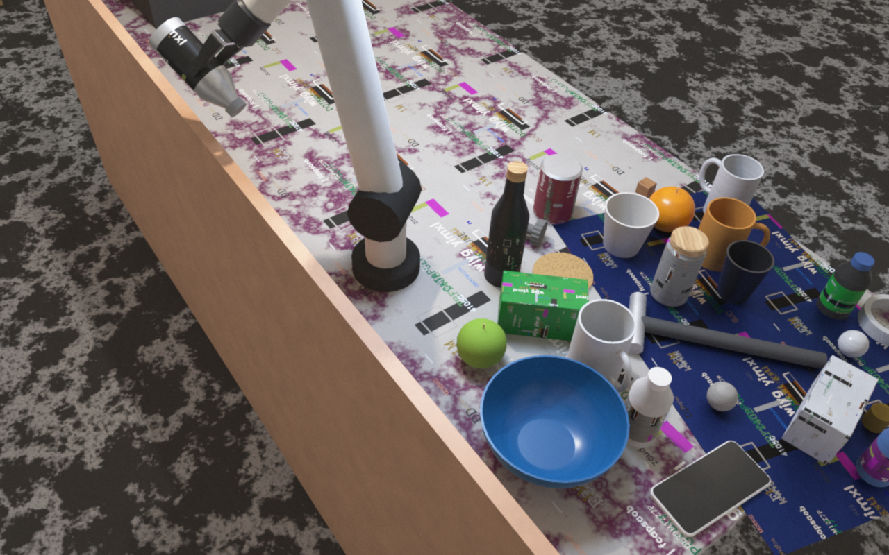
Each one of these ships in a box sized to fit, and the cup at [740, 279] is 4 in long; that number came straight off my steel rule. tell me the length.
4 in
